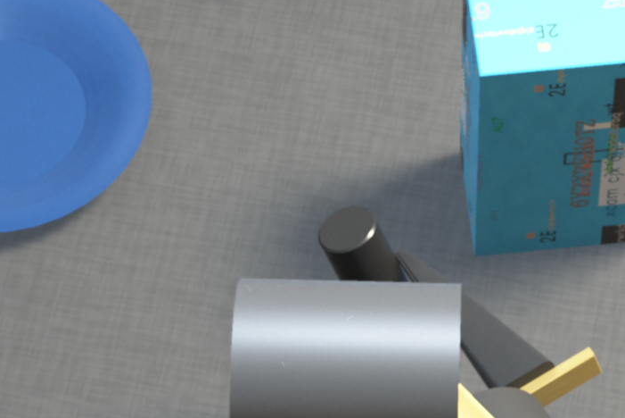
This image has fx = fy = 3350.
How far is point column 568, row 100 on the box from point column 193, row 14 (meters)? 0.28 m.
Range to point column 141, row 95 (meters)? 1.78 m.
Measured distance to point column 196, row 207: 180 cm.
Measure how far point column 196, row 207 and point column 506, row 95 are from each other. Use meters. 0.22 m.
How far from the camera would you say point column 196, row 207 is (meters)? 1.8 m.
